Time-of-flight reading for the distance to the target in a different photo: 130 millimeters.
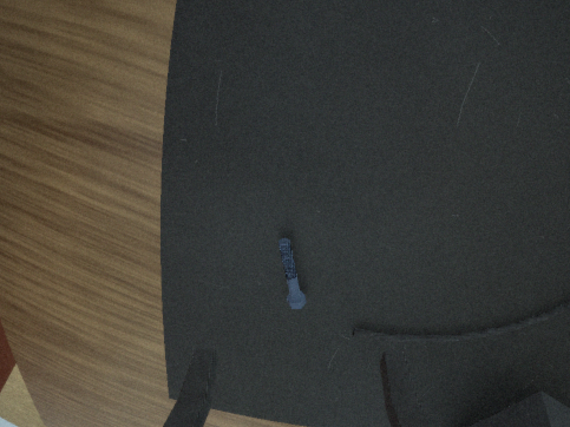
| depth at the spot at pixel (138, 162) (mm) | 168 |
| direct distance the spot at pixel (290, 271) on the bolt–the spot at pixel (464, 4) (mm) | 149 |
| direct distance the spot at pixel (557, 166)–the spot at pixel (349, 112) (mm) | 107 |
